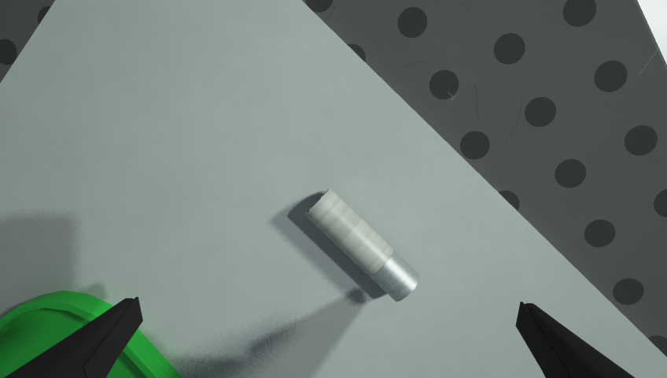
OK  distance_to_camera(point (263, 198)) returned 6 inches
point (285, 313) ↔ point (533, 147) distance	4 inches
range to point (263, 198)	6 inches
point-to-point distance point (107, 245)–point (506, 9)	7 inches
